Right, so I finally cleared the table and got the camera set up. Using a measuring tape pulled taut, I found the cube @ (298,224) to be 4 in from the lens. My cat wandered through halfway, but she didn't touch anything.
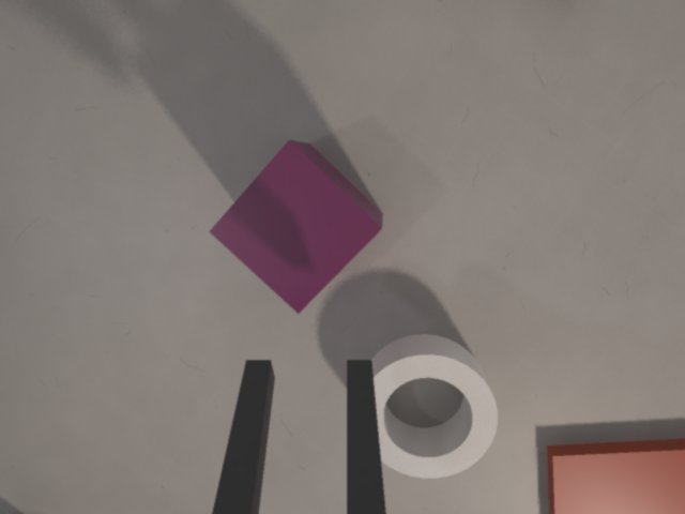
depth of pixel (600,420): 5 in
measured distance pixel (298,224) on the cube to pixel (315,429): 3 in
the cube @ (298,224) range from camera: 4 in
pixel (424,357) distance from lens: 5 in
